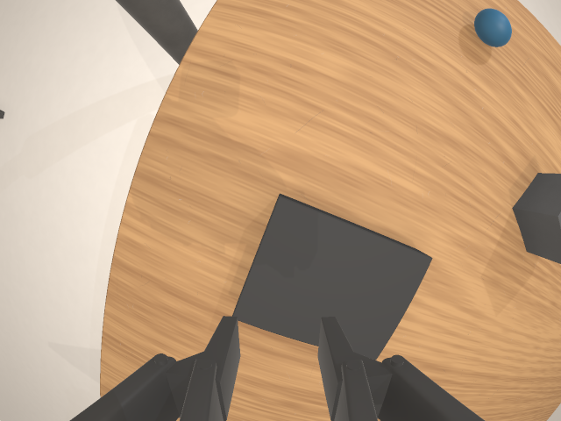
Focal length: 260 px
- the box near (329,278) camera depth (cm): 16.9
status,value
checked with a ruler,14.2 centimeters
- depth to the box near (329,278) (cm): 14.2
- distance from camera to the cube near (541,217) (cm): 12.6
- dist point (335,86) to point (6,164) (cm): 129.4
